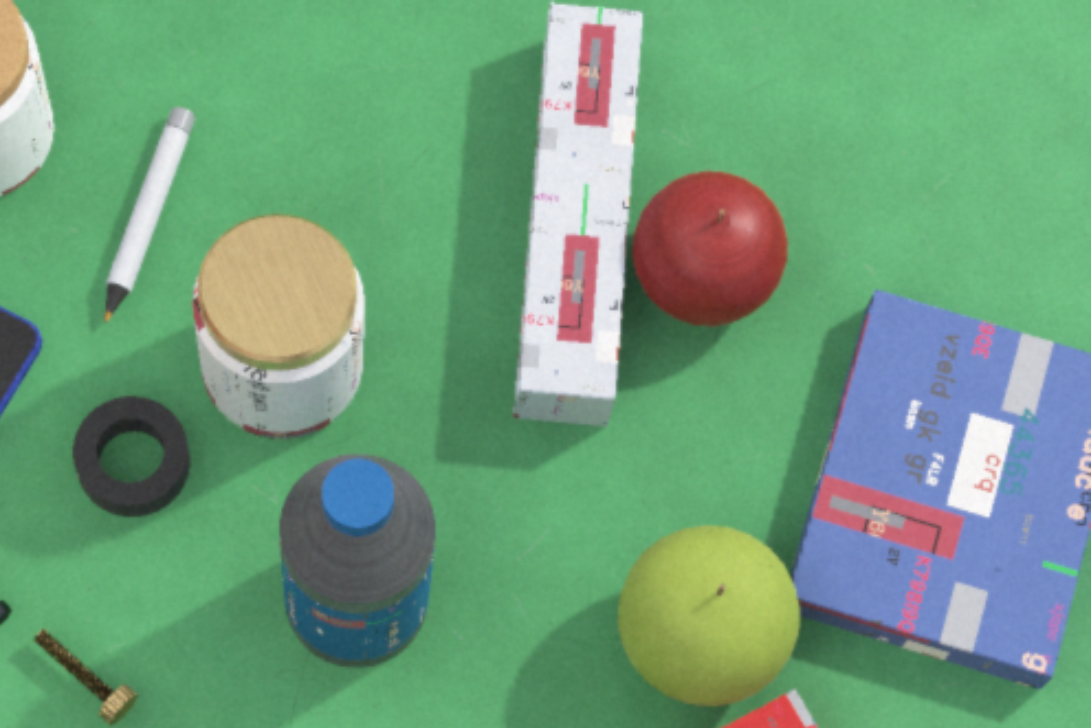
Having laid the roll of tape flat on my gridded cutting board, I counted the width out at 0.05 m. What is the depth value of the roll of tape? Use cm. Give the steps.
True size: about 5.0 cm (as stated)
Endpoints: (73, 456), (188, 456)
Size in pixels = 188 - 73 = 115 px
Focal length: about 2700 px
Distance from the camera = focal length * true size / size in pixels = 2700 * 5.0 / 115 = 117.4 cm
